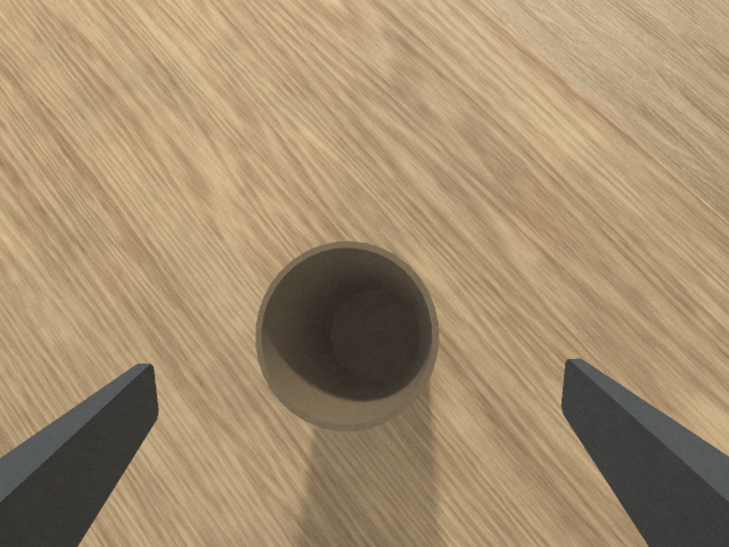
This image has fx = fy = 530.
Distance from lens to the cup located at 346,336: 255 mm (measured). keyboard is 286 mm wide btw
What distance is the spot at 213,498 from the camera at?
262 mm
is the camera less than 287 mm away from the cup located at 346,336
yes
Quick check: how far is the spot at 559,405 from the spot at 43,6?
368 mm
